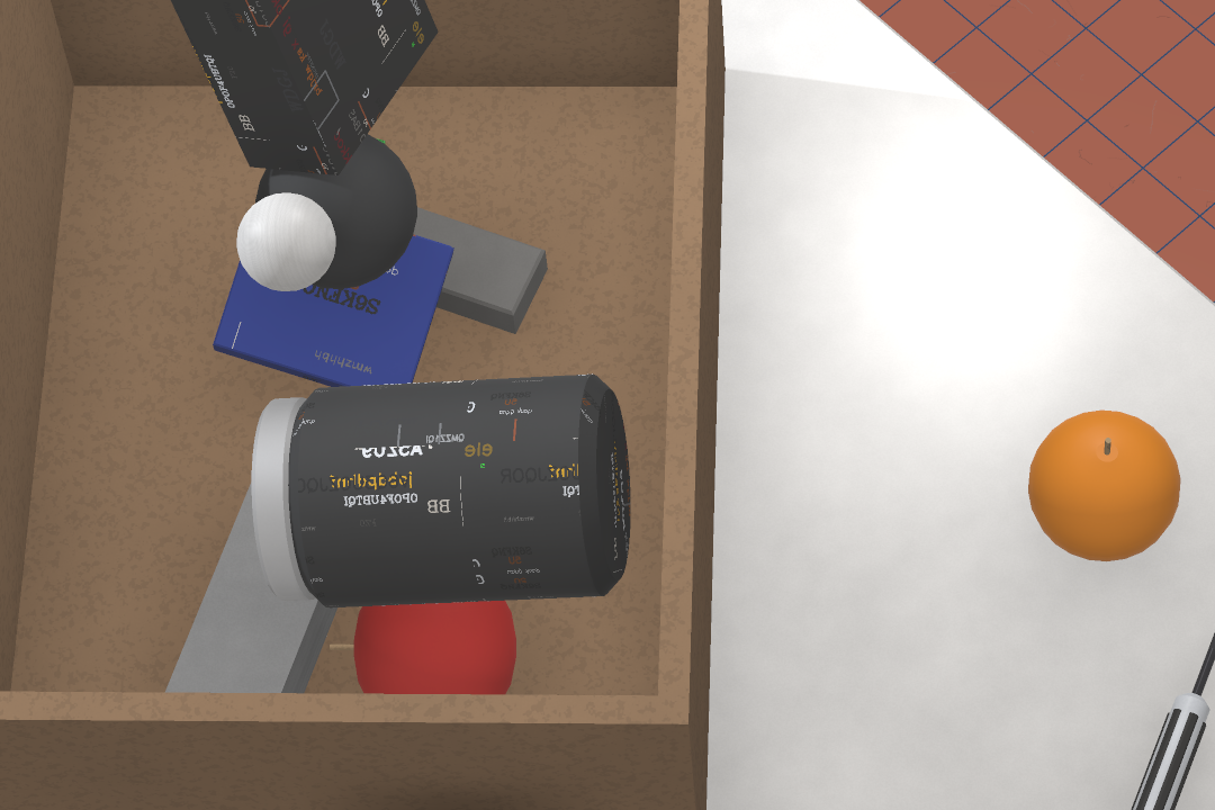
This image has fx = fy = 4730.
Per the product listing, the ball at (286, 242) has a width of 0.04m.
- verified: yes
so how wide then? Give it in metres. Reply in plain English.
0.04m wide.
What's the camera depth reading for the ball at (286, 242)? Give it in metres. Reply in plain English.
That's 1.93m.
